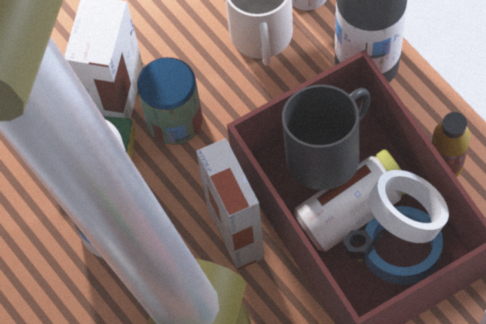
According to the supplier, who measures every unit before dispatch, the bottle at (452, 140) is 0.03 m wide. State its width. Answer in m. 0.03 m, as you mentioned.
